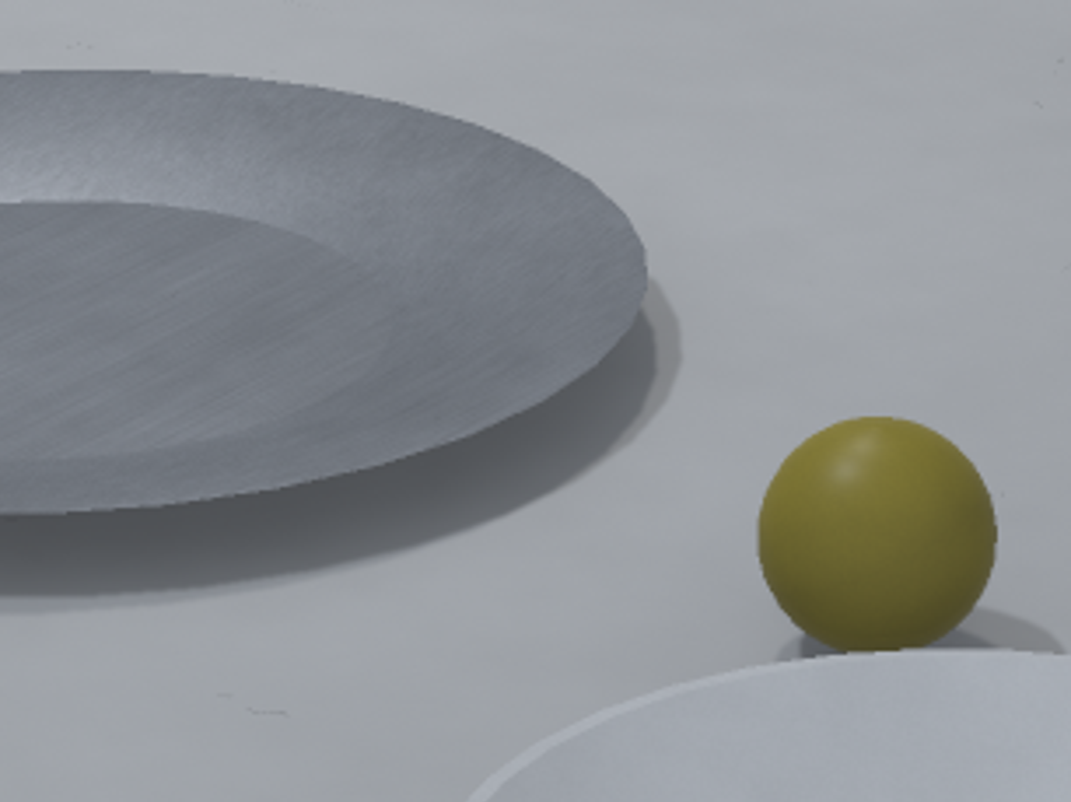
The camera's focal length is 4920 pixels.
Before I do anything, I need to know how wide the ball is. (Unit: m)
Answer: 0.041
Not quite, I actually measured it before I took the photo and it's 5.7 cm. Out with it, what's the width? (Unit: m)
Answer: 0.057
